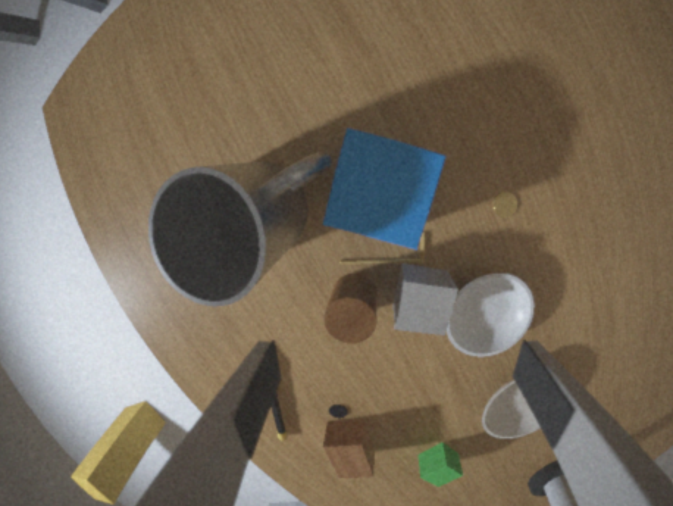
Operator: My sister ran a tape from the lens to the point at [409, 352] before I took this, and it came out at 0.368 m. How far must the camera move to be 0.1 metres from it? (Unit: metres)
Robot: 0.268 metres
